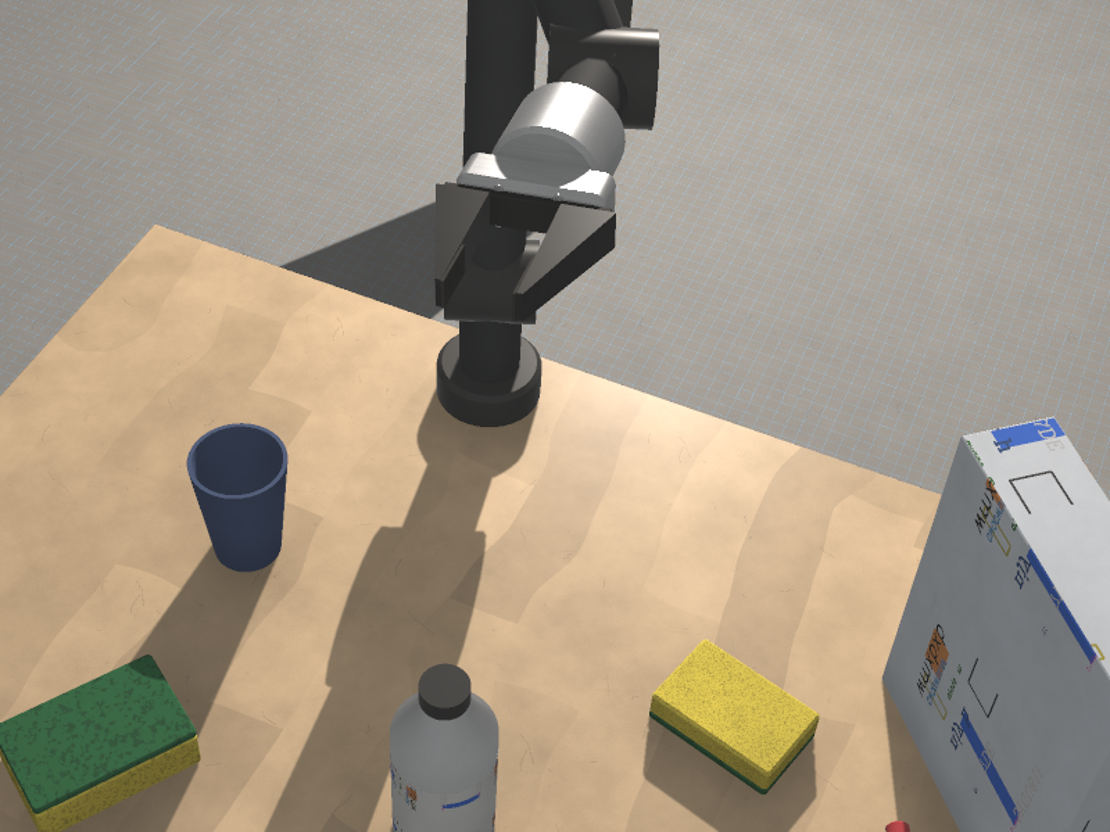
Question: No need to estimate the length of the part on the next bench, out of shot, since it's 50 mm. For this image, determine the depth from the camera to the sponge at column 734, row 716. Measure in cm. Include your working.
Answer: True size ≈ 6.6 cm
Opposite edges: (705, 755), (760, 675)
Size in pixels = √((760 - 705)² + (755 - 675)²) = 97 px
Focal length ≈ 1780 px
Distance from the camera = focal length · true size / size in pixels = 1780 · 6.6 / 97 = 121.1 cm
